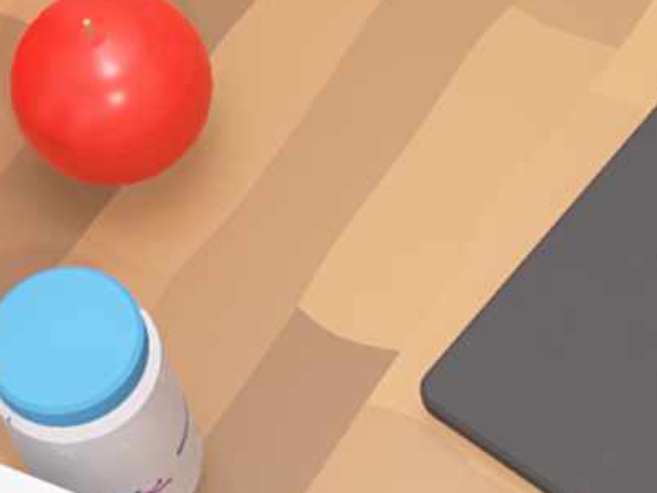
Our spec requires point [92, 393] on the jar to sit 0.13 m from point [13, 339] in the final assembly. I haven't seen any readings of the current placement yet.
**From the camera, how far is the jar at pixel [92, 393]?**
1.22 m

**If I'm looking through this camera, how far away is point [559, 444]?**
1.29 m

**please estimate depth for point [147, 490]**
1.28 m

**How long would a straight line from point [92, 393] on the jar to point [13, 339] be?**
0.04 m

